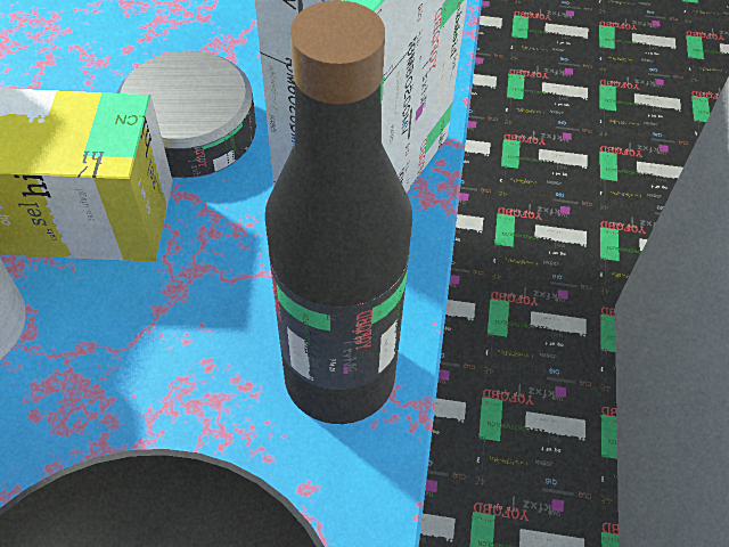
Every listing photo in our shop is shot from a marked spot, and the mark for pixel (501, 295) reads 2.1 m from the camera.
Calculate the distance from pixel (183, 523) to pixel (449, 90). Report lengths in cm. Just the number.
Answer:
38.2
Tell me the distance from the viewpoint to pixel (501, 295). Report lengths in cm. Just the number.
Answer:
210
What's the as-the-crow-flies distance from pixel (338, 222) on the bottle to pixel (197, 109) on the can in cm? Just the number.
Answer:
31.5
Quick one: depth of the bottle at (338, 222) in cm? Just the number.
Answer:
41.5
